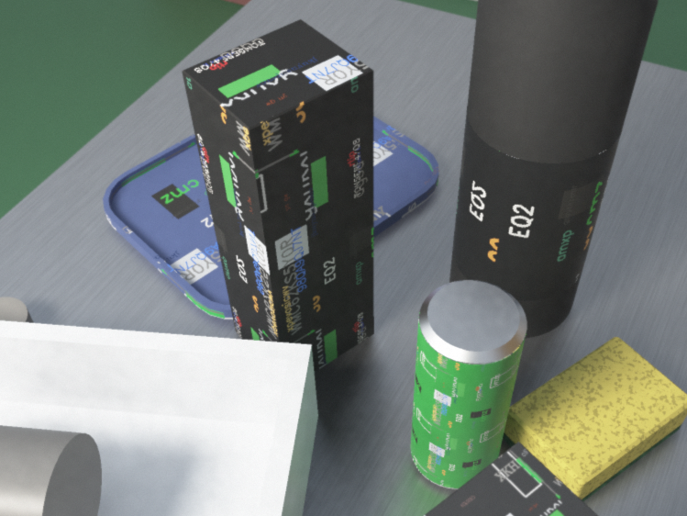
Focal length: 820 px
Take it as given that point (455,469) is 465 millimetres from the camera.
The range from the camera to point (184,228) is 640 millimetres.
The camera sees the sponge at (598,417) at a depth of 481 millimetres.
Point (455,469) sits 465 millimetres from the camera.
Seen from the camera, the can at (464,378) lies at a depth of 400 millimetres.
